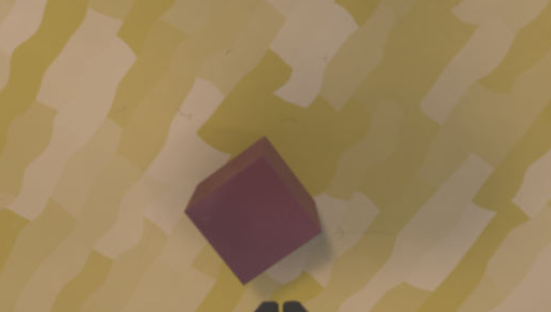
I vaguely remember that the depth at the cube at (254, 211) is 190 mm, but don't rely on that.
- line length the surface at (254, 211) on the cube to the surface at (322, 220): 47 mm
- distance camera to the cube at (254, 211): 192 mm
